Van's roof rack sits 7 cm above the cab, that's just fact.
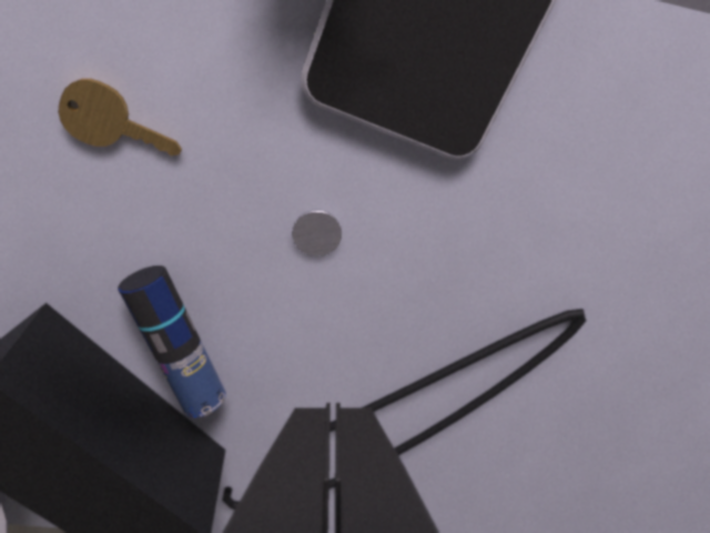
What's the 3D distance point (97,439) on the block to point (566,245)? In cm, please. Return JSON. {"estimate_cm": 21.6}
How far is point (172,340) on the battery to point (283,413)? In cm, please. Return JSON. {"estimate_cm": 7.7}
